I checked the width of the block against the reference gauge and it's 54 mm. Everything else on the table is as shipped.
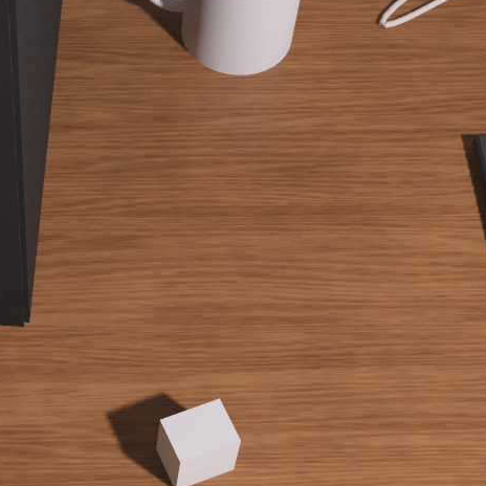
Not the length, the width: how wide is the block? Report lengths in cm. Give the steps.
Physical span ≈ 5.4 cm (from the question)
There's nothing to calculate: the width is 5.4 cm.
